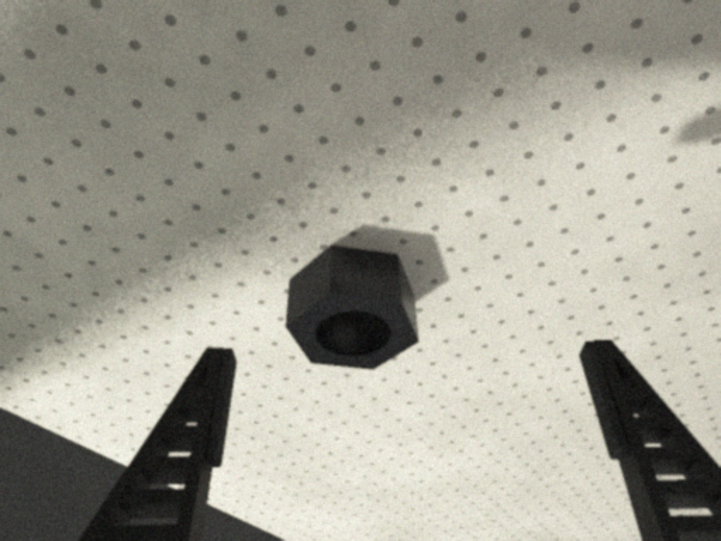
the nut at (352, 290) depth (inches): 7
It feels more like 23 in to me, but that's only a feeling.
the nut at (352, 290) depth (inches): 7
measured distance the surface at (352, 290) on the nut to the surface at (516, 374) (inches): 4.1
